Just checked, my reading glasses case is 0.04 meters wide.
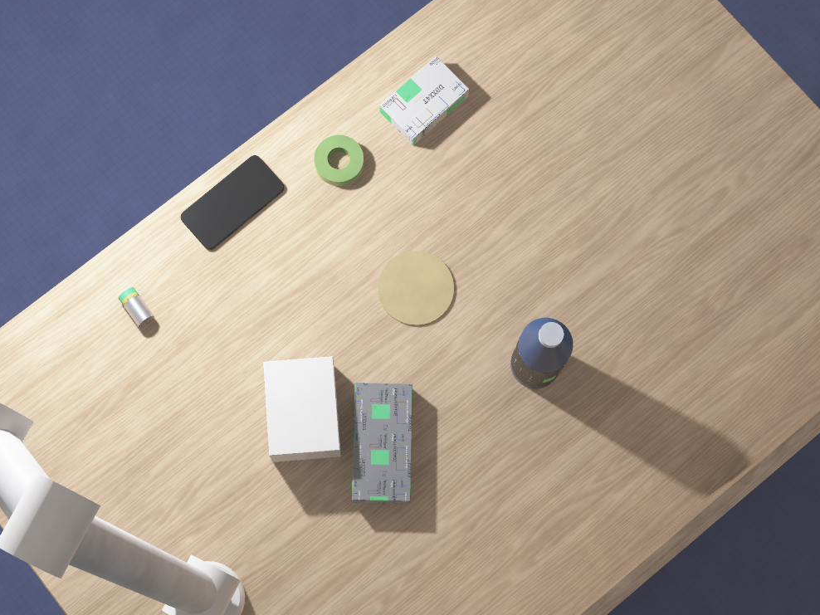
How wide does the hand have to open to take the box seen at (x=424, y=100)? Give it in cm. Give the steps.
Depth ≈ 212.5 cm
Edges: (407, 81), (441, 119)
Apparent size = √((441 - 407)² + (119 - 81)²) = 51 px
Focal length ≈ 1520 px
Actual size = depth · apparent size / focal length = 212.5 · 51 / 1520 = 7.1 cm
